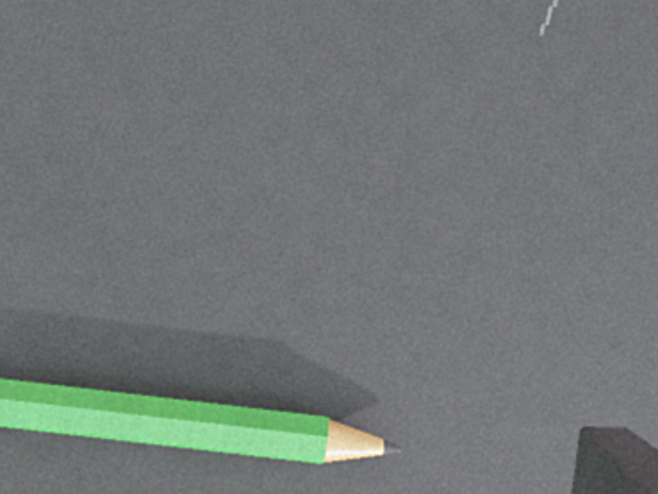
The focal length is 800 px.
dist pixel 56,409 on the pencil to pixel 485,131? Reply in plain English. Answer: The 3D distance between pixel 56,409 on the pencil and pixel 485,131 comes to 0.109 metres.
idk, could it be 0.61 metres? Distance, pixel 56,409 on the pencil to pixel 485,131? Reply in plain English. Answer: The Euclidean distance from pixel 56,409 on the pencil to pixel 485,131 measures 0.109 metres.
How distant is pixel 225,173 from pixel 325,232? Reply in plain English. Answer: A straight line from pixel 325,232 to pixel 225,173 would be 0.025 metres long.
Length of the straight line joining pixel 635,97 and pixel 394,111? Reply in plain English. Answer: The straight-line distance between pixel 635,97 and pixel 394,111 is 0.051 metres.
